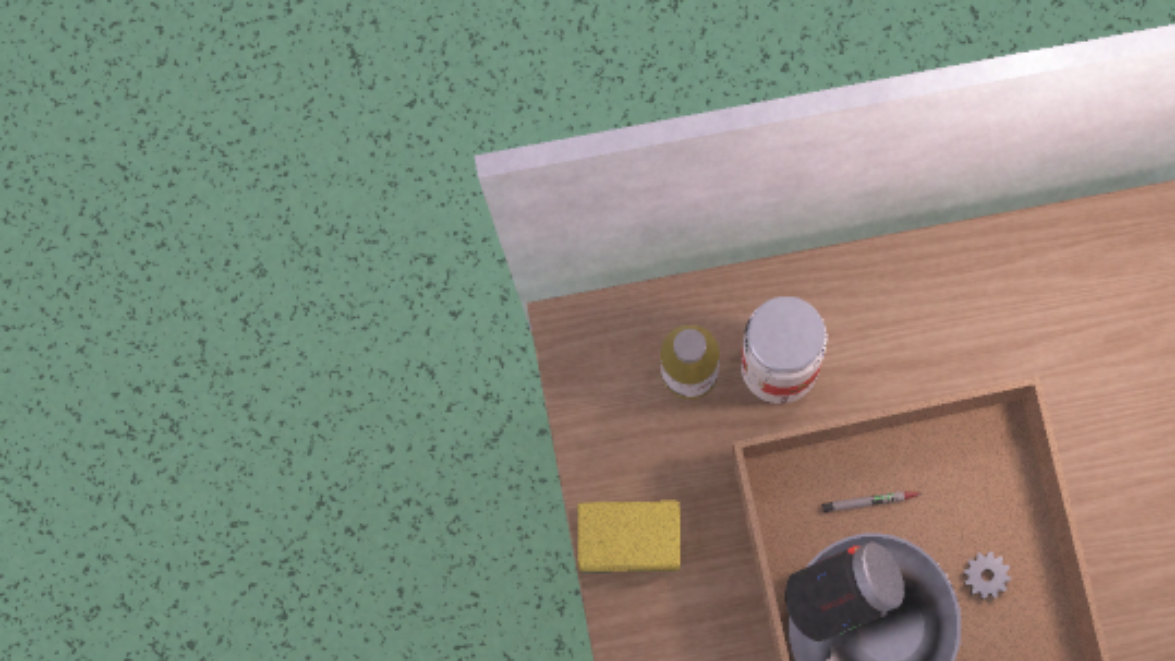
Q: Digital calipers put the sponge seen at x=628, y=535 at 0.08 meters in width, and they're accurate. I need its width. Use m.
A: 0.08 meters
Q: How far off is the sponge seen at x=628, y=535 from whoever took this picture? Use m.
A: 2.38 meters
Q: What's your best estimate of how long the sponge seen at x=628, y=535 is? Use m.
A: 0.12 meters
